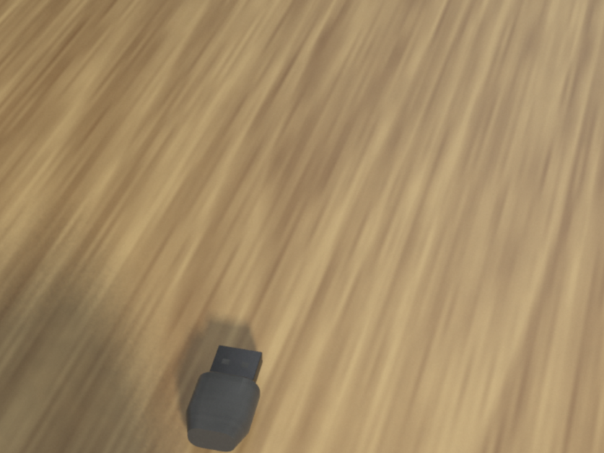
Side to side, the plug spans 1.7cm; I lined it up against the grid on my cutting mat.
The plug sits 27.9cm from the camera.
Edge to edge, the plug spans 1.7cm.
